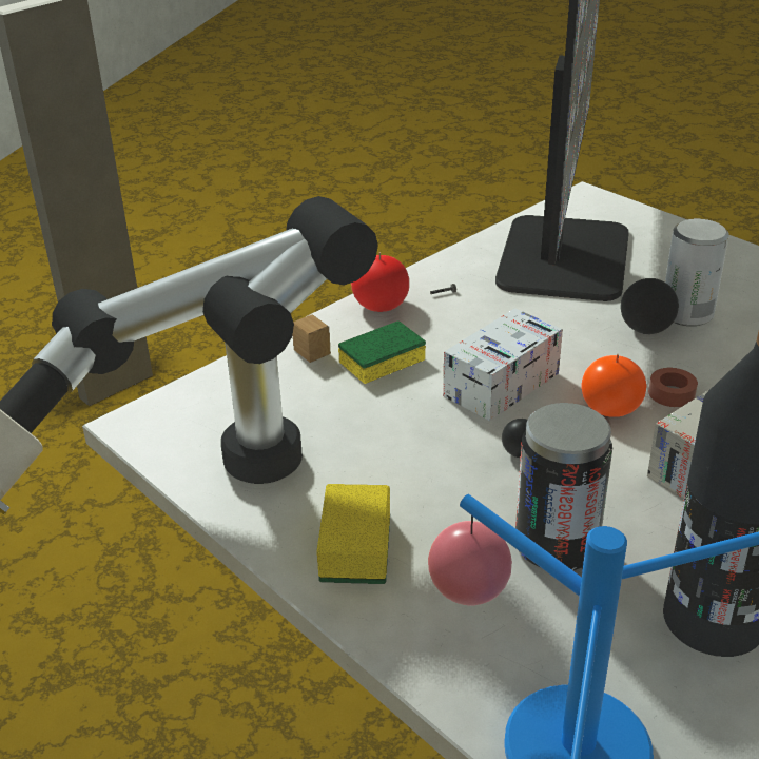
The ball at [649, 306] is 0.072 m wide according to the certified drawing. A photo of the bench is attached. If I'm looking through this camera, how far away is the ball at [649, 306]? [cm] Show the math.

True size ≈ 7.2 cm, as given
Endpoints: (620, 306), (678, 306)
Size in the image = 678 - 620 = 58 px
Focal length ≈ 1060 px
Distance = focal length · true size / size in the image = 1060 · 7.2 / 58 = 131.6 cm
